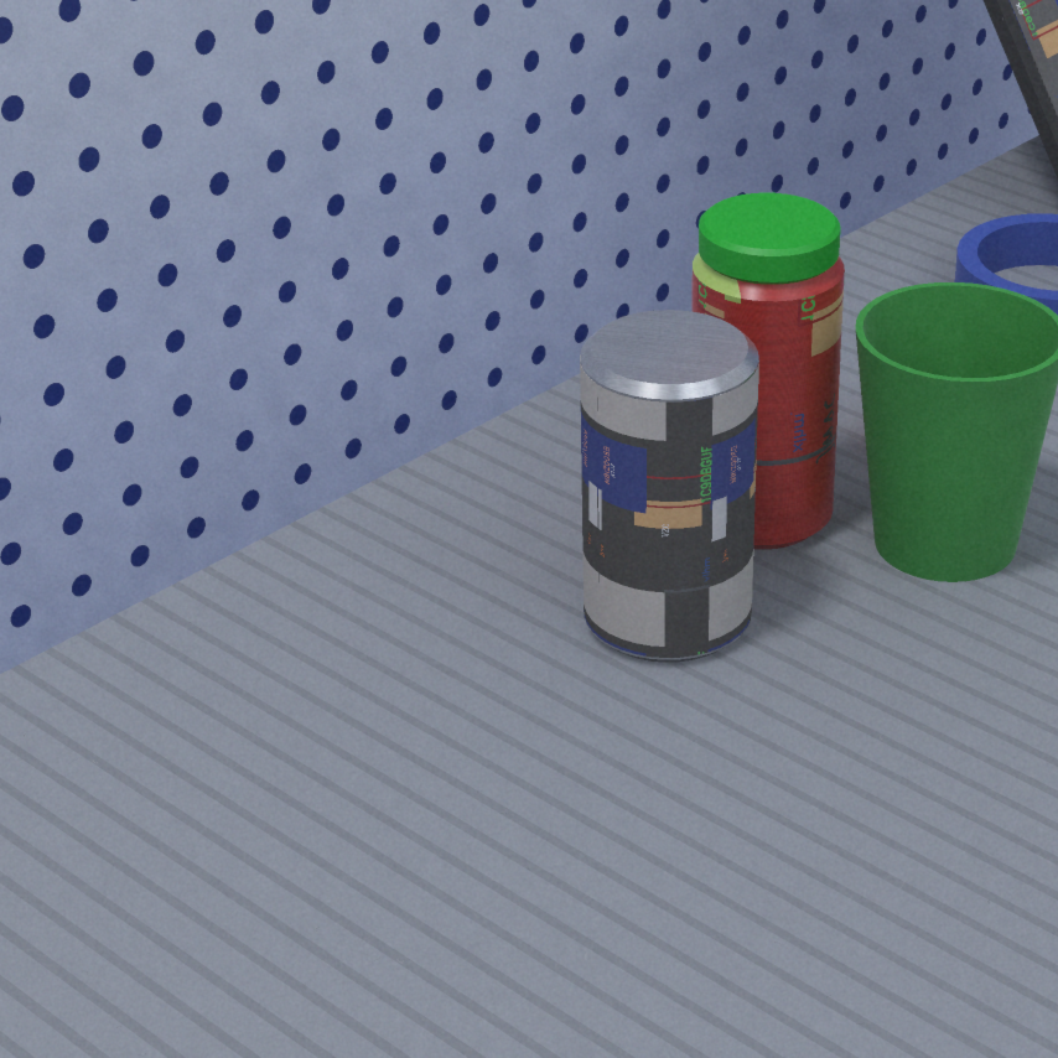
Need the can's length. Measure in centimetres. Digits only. 13.4
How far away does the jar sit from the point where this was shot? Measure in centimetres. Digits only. 96.7
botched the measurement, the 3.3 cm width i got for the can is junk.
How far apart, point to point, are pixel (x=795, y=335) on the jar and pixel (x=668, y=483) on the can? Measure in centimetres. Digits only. 9.6
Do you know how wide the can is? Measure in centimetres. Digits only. 6.4
